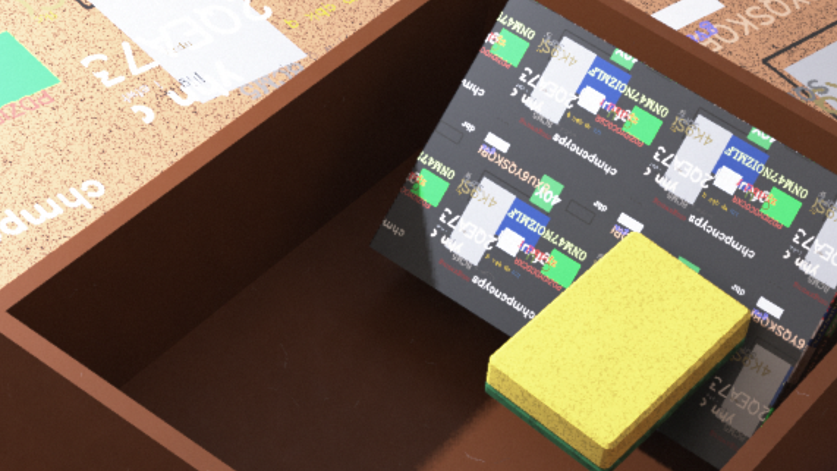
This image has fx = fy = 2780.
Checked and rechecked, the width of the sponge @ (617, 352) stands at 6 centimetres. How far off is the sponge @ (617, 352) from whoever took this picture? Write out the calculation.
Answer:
Actual size = 6.0 cm, as given
Edge pixels: (563, 294), (675, 410)
Size in the image = sqrt((675 - 563)^2 + (410 - 294)^2) = 161 px
Distance = focal length * actual size / size in the image = 2780 * 6.0 / 161 = 103.6 cm
